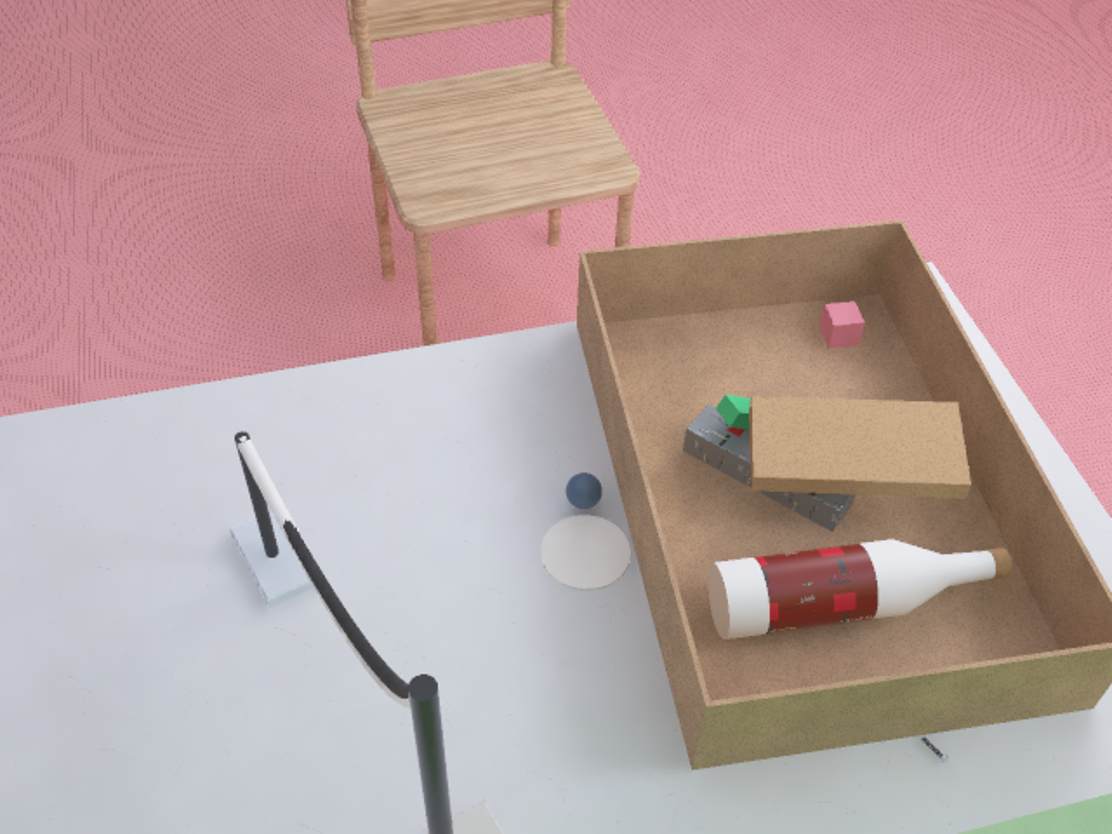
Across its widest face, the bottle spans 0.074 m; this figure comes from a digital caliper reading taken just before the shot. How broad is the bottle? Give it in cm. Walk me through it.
Physical span ~ 7.4 cm (given)
No estimate is needed, so the answer is 7.4 cm.
